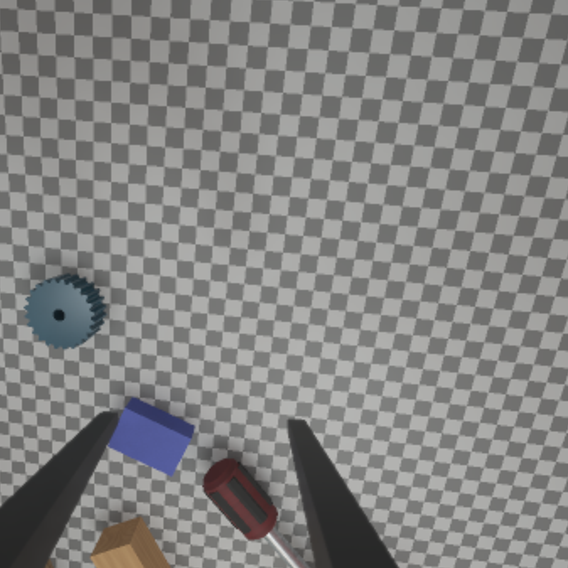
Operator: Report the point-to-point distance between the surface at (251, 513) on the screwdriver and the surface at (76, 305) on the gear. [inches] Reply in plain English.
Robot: Around 6.1 inches.
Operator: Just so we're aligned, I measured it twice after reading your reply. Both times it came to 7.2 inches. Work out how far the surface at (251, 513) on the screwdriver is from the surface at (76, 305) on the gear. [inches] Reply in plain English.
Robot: I'll go with the given 7.2 inches.
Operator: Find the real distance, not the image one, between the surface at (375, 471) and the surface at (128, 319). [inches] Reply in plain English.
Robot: It comes to 8.2 inches.
